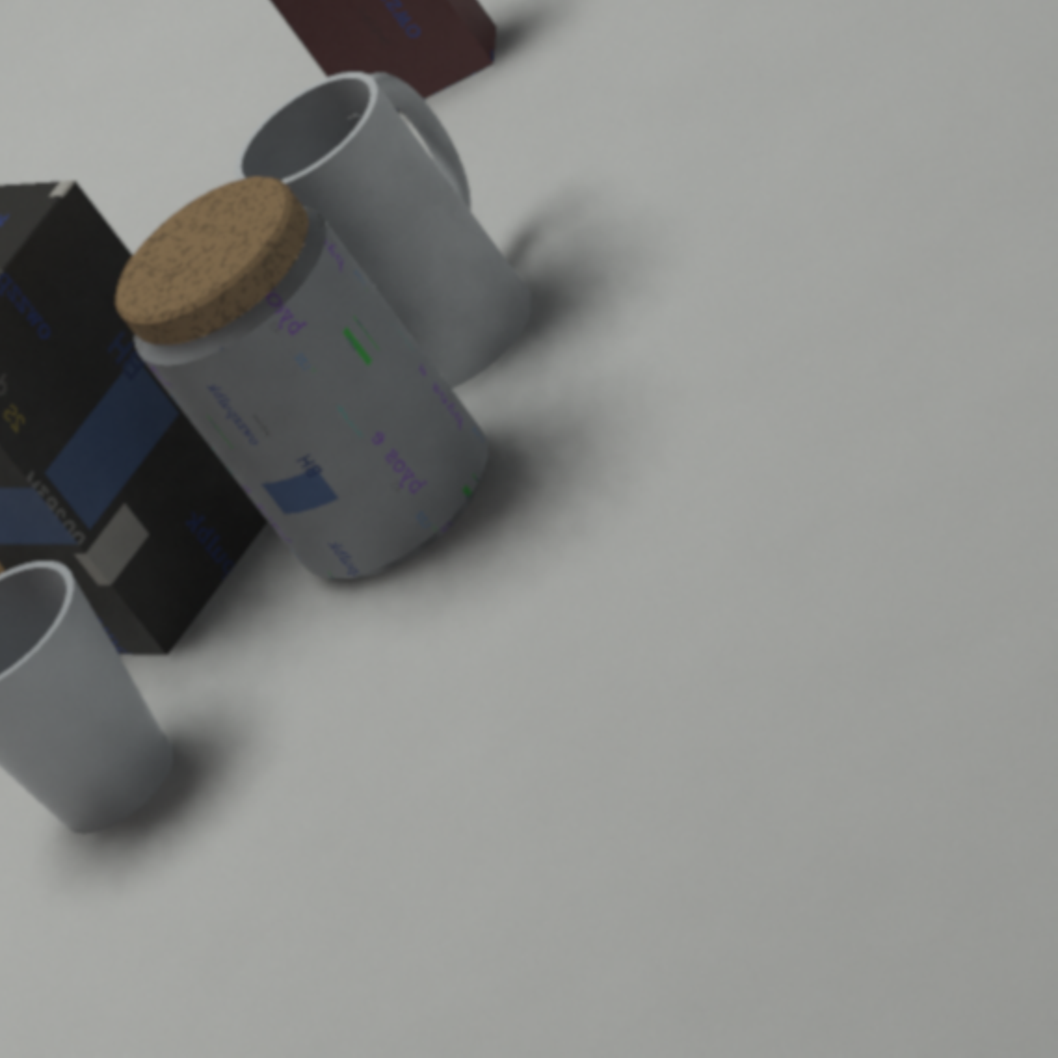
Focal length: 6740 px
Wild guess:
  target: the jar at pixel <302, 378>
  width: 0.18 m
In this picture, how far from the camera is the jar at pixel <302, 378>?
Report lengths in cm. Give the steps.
Actual size ≈ 8.4 cm
Edge pixels: (213, 446), (393, 311)
Size in the image = √((393 - 213)² + (446 - 311)²) = 225 px
Distance from the camera = focal length × actual size / size in the image = 6740 × 8.4 / 225 = 251.6 cm
